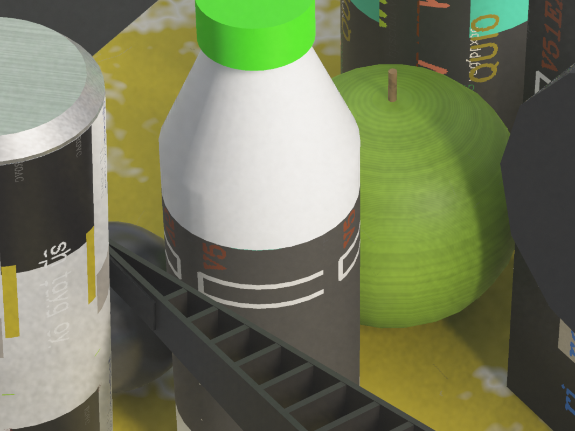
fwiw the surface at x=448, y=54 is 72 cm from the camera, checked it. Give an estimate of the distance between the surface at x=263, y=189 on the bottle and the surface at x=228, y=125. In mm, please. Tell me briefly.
18 millimeters
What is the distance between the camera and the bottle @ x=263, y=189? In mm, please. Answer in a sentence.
That's 592 millimeters.
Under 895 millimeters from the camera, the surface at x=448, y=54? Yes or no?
yes
